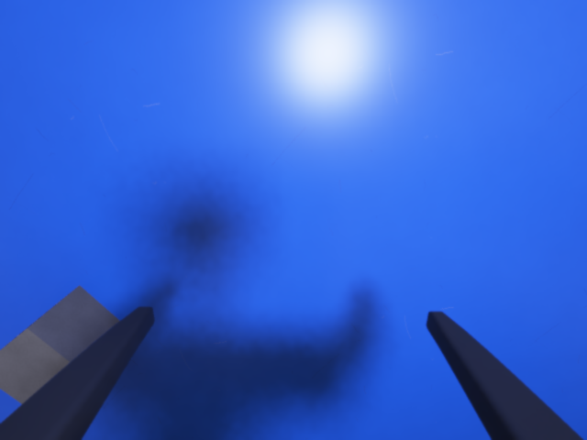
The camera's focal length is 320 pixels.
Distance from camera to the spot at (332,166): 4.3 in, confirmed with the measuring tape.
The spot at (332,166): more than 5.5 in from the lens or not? no
